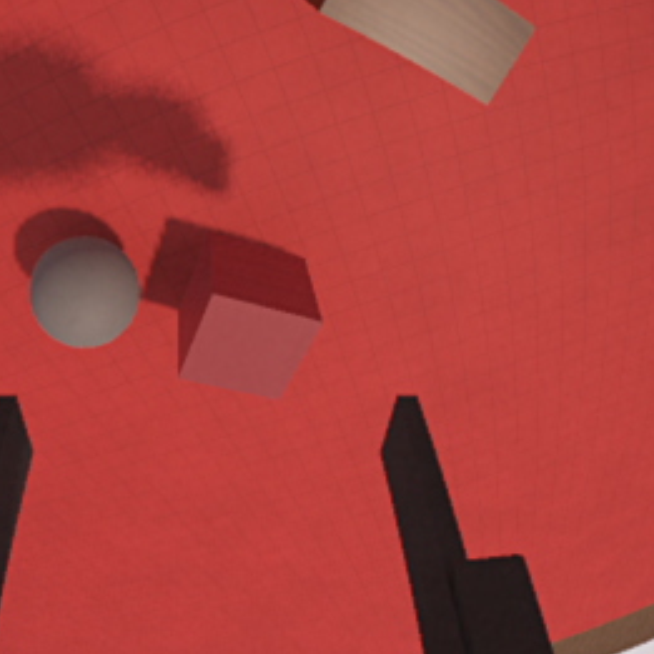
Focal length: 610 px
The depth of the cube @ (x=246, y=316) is 0.2 m.
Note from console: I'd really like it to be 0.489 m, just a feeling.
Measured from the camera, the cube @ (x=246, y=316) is 0.2 m away.
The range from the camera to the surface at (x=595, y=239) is 0.256 m.
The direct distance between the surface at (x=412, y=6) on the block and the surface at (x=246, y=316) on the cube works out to 0.109 m.
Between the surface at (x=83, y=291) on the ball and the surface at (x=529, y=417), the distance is 0.247 m.
